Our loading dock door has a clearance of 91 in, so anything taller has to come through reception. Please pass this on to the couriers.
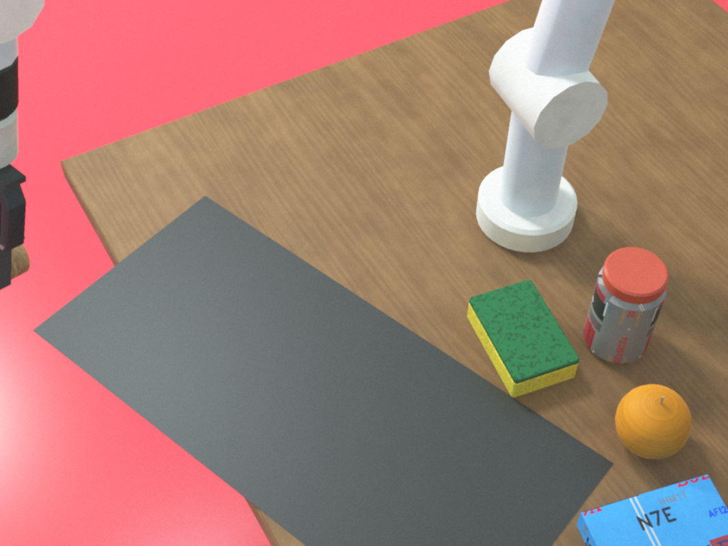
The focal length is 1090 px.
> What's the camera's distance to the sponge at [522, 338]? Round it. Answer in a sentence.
The camera is 41 in from the sponge at [522, 338].
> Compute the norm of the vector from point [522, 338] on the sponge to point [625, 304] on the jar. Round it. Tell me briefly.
Straight line: 4 in.
